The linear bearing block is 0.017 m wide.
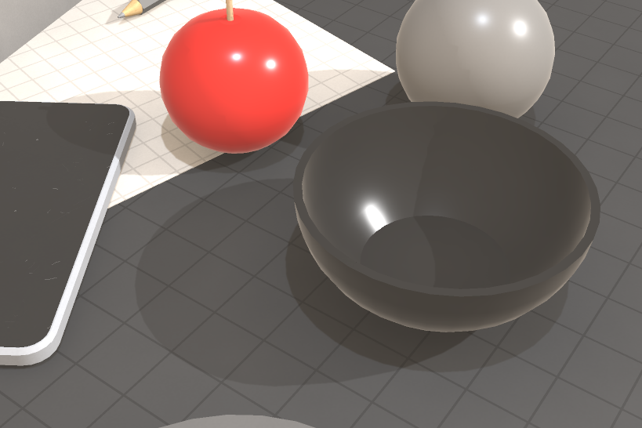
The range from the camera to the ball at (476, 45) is 0.33 m.
